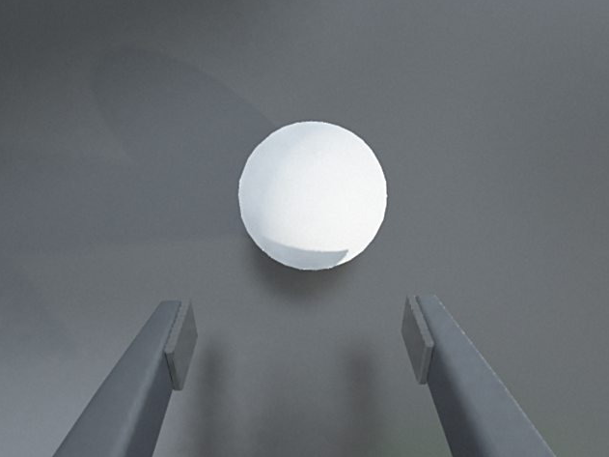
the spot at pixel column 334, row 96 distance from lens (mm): 217
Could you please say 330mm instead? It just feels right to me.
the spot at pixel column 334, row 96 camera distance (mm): 217
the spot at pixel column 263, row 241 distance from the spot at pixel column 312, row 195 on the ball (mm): 27
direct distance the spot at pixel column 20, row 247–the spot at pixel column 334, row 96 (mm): 163
